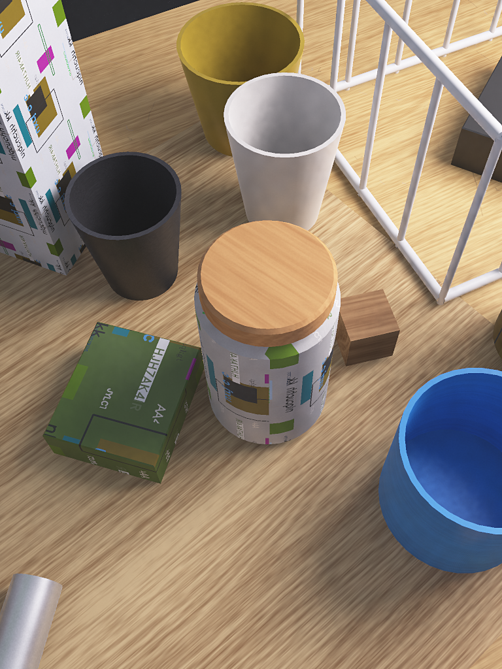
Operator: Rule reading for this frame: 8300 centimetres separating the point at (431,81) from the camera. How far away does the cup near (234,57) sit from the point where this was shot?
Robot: Looks like 56.2 centimetres.
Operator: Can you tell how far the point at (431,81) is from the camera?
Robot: 8300 centimetres can't be right. It looks like about 60.5 centimetres.
